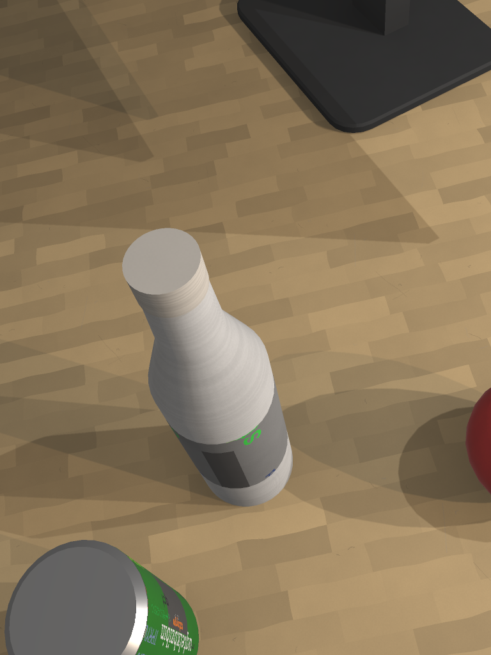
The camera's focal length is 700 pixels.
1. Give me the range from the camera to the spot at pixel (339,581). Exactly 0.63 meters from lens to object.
0.63 meters.
